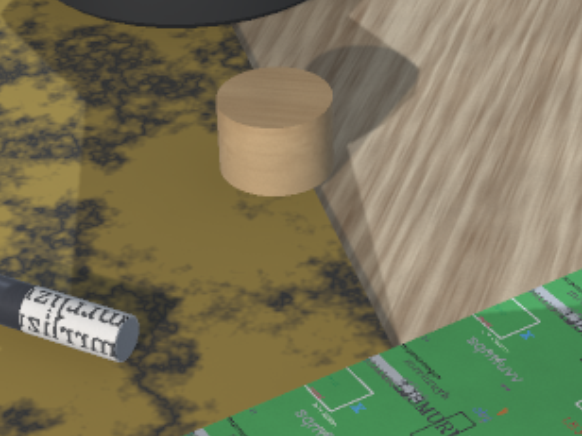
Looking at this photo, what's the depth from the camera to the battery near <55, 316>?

approx. 57.6cm

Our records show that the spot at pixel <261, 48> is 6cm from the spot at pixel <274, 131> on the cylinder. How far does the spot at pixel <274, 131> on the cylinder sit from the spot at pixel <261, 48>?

6cm

